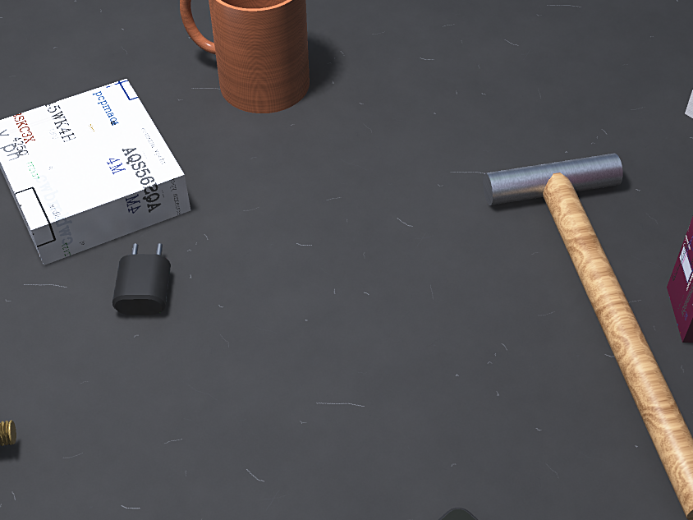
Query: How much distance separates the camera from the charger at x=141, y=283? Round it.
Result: ~31 inches
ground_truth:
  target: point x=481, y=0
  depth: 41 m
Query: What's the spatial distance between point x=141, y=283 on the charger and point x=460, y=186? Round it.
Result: ~11 inches
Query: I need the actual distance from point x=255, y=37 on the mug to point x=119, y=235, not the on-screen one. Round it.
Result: ~8 inches
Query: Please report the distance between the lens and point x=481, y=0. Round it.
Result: Roughly 41 inches. The 41 m figure must have the wrong number or unit.
